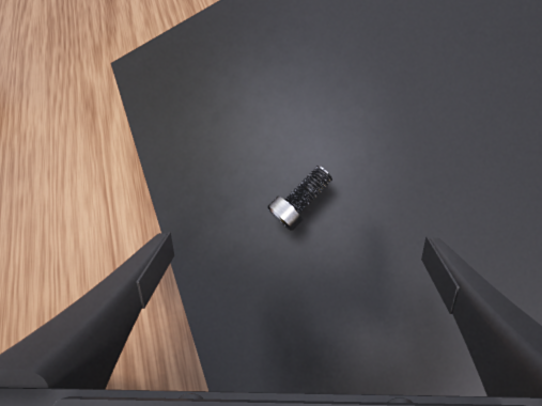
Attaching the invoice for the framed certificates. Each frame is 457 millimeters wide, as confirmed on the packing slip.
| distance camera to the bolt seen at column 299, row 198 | 181 millimeters |
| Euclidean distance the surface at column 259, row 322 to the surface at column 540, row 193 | 149 millimeters |
